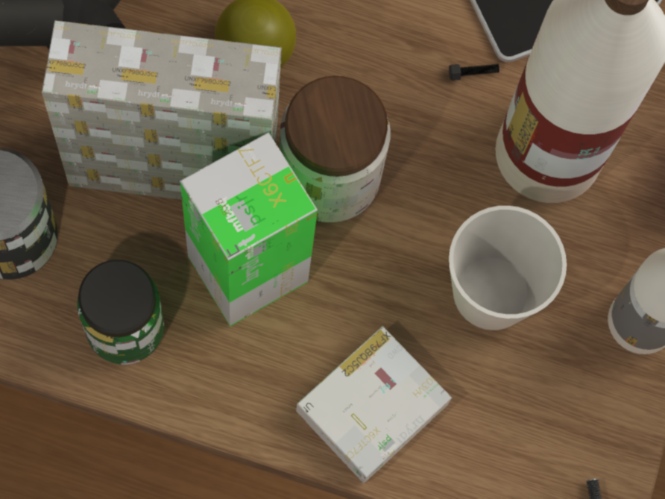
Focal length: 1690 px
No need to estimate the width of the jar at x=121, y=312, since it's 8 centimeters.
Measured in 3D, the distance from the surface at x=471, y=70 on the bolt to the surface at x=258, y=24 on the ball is 24 centimeters.
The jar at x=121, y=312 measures 8 centimeters across.
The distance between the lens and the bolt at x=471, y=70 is 181 centimeters.
